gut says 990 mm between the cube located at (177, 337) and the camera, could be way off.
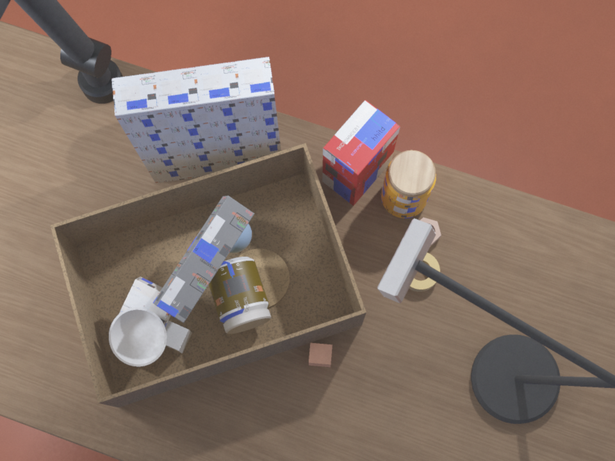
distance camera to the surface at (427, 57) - 2168 mm
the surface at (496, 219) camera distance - 1323 mm
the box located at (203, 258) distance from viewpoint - 1183 mm
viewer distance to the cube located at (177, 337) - 1246 mm
